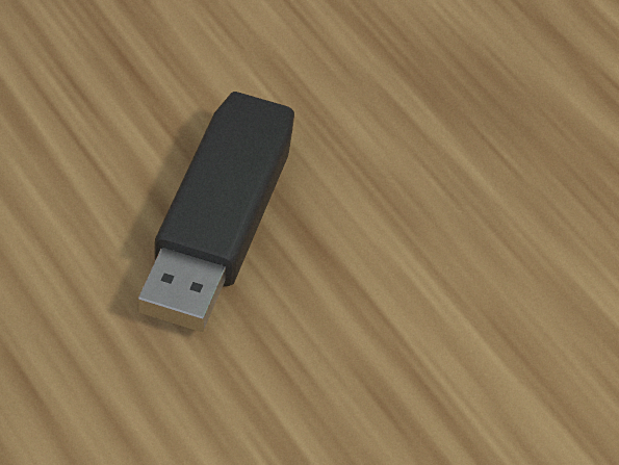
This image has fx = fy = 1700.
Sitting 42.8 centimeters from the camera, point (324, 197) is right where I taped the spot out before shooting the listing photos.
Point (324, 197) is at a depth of 42.8 centimeters.
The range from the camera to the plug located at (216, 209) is 40.7 centimeters.
